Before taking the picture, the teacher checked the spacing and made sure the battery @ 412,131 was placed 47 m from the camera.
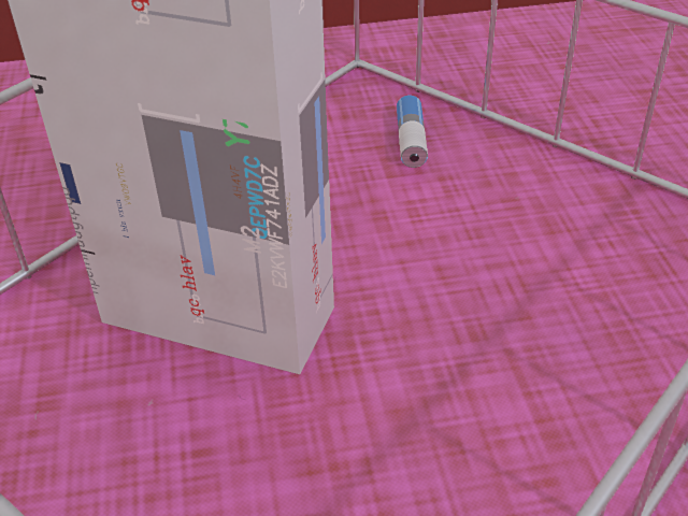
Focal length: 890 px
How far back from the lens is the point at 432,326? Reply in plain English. I'd estimate 38.6 cm.
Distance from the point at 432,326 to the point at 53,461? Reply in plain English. About 16.4 cm, straight-line.
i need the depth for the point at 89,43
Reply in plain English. Roughly 29 cm from the viewpoint.
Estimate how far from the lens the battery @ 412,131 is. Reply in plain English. 47 m can't be right. It looks like about 47.3 cm.
